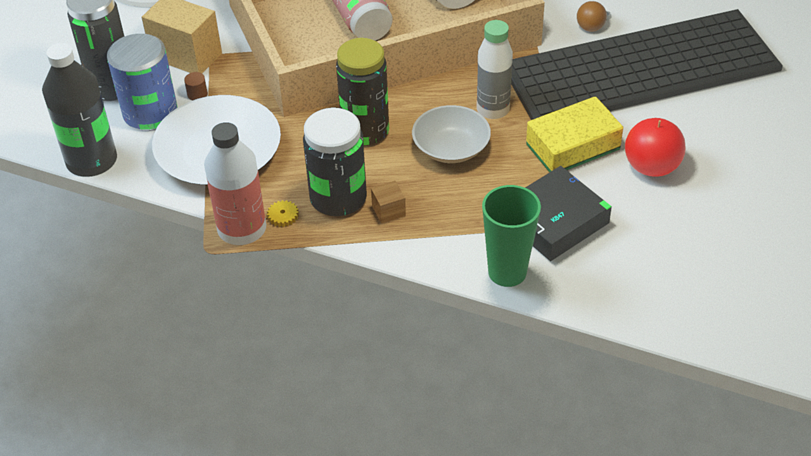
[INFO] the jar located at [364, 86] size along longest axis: 0.5 ft
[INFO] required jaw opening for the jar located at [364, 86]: 0.2 ft
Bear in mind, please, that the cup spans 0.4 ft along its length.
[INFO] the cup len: 0.4 ft
